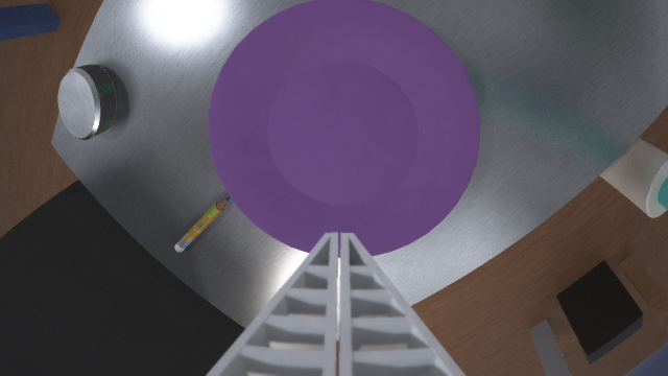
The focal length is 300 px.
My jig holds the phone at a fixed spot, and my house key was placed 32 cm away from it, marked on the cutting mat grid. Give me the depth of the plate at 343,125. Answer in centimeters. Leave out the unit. 25.2
